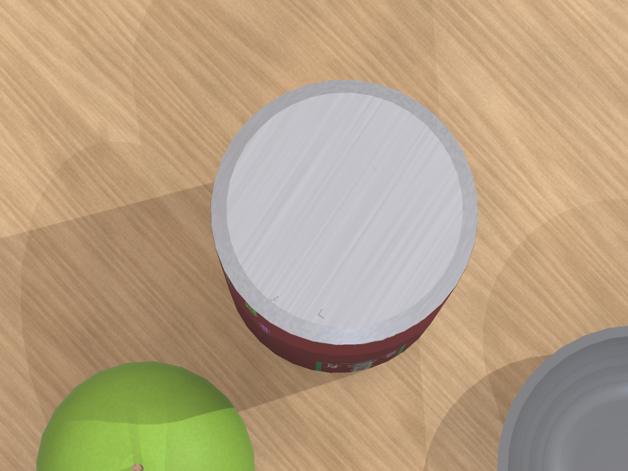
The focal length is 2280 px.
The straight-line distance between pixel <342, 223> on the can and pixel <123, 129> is 14.4 cm.
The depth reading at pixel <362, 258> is 55.6 cm.
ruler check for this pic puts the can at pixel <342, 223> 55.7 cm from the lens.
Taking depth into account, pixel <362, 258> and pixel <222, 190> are 3.8 cm apart.
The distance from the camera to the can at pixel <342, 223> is 55.7 cm.
